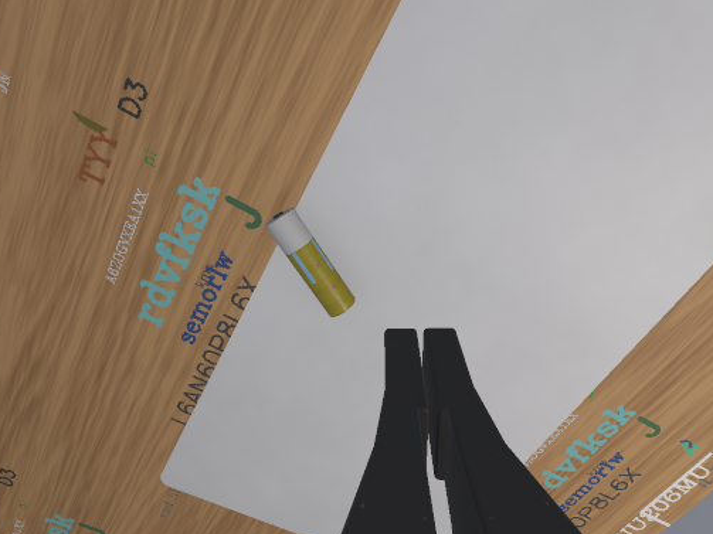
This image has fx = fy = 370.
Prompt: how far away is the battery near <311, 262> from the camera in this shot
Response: 20.7 centimetres

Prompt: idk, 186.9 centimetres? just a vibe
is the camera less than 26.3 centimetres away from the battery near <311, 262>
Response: yep

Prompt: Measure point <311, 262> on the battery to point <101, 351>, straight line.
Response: 16.4 centimetres

